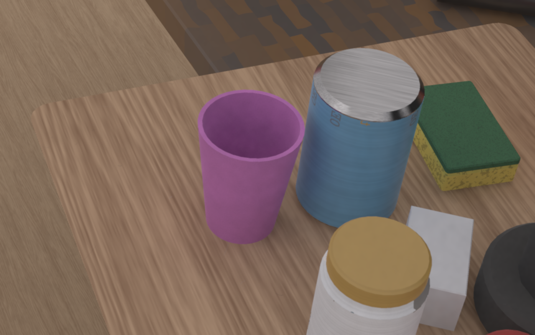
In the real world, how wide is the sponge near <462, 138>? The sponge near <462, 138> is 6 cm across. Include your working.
Physical size ≈ 6.0 cm (given)
There's nothing to calculate: the width is 6.0 cm.
